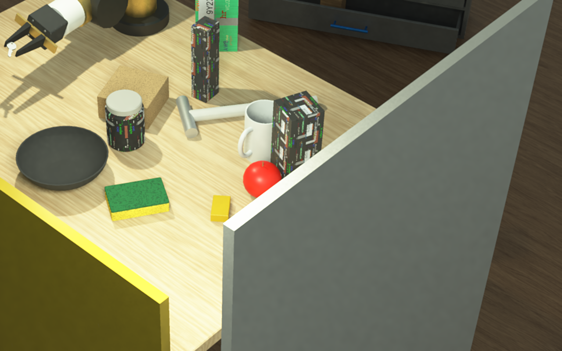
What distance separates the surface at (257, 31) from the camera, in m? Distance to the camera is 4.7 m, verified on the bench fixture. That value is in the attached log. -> 4.7 m
